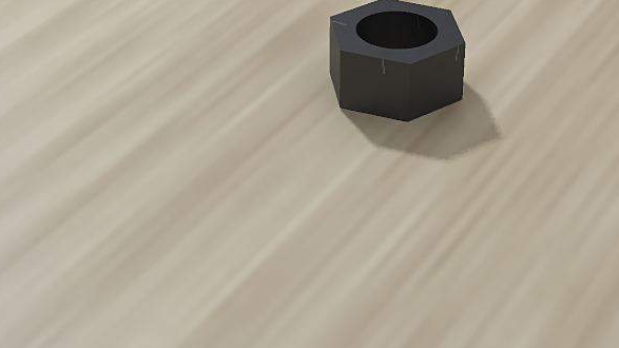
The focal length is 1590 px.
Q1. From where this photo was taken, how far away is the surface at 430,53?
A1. About 9.4 in.

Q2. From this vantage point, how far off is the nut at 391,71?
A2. About 9.3 in.

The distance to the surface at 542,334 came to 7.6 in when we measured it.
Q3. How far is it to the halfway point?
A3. 3.8 in.

